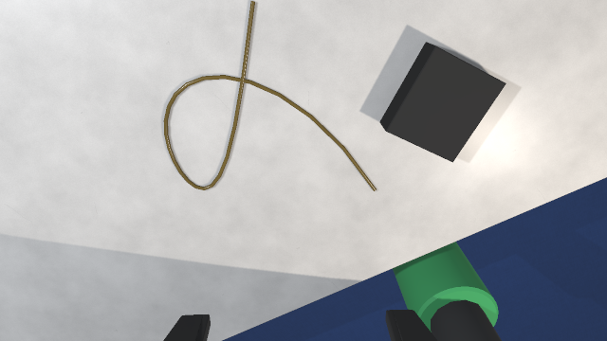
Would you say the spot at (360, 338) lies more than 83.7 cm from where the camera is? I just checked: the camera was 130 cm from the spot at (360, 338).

Yes.

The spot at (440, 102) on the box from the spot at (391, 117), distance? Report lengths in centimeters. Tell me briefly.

Straight line: 3.2 cm.

